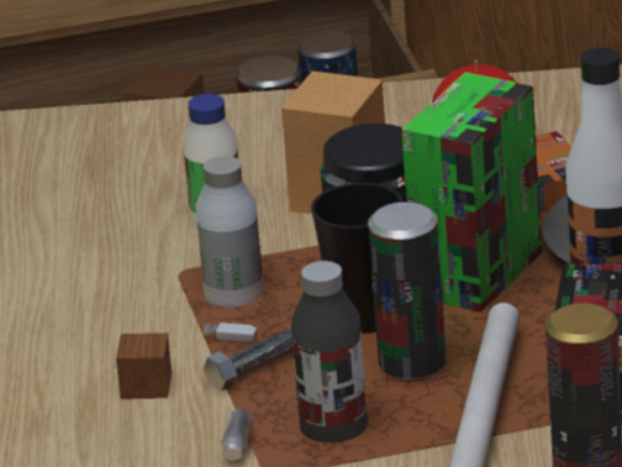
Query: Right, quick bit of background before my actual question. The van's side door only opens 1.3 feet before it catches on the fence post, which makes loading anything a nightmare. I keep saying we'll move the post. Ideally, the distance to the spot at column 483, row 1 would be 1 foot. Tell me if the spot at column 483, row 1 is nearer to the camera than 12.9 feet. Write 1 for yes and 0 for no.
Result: 0
